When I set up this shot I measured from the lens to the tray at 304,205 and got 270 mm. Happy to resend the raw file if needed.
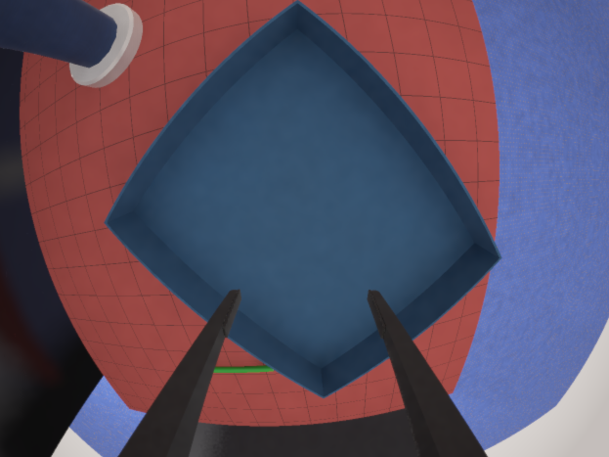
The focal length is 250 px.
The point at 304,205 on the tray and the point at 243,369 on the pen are 259 mm apart.
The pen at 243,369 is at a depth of 333 mm.
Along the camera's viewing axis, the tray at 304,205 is 270 mm out.
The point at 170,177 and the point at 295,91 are 166 mm apart.
